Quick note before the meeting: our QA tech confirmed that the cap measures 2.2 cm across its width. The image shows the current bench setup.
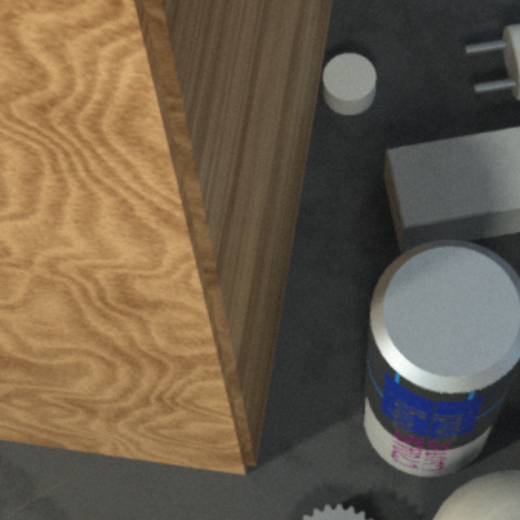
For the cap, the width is 2.2 cm.
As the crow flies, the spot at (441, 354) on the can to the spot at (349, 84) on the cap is 20.3 cm.
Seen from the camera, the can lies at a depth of 50.9 cm.
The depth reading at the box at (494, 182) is 64.4 cm.
